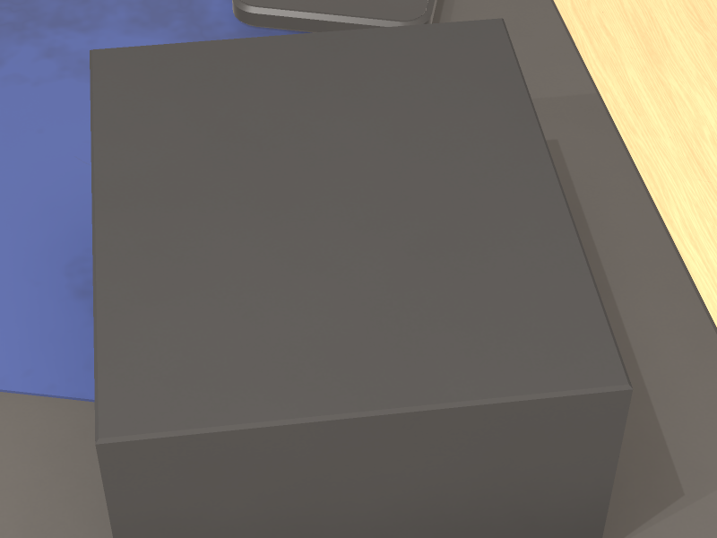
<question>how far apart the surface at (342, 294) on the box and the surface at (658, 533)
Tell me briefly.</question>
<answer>Estimated: 100 mm.</answer>
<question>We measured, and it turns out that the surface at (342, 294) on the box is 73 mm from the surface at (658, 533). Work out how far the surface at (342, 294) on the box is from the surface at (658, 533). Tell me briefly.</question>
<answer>It comes to 73 mm.</answer>
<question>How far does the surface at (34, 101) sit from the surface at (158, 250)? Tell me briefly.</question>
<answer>I get 113 mm.</answer>
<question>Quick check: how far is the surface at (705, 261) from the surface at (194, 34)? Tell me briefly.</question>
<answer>982 mm</answer>
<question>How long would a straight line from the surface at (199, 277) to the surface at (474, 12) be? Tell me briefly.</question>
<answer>I get 156 mm.</answer>
